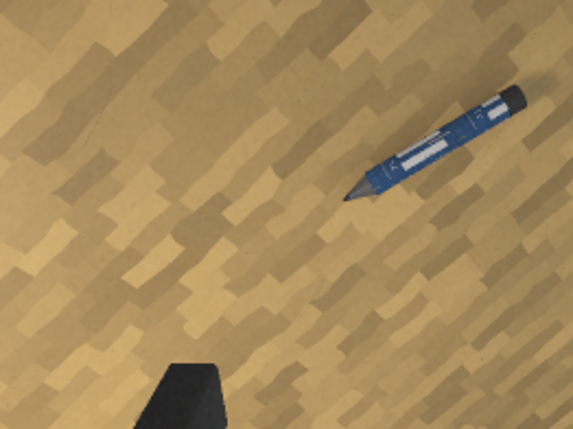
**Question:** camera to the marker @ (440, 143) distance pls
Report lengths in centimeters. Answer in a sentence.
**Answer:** The marker @ (440, 143) sits 38.1 cm from the camera.

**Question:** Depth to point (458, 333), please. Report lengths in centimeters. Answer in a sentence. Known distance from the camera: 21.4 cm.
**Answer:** Measured from the camera, point (458, 333) is 21.4 cm away.

